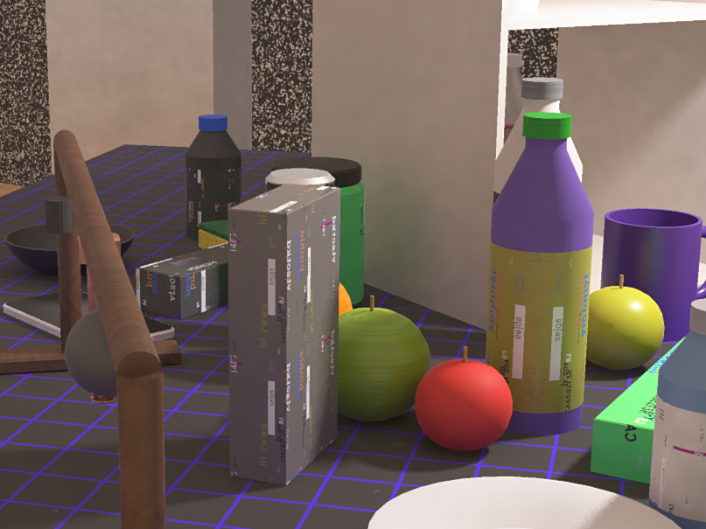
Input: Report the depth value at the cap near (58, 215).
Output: about 92.4 centimetres
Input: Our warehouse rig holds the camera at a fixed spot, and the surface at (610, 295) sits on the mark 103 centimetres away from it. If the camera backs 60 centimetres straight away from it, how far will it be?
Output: 163 centimetres
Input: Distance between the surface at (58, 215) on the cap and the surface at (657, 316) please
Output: about 43.5 centimetres
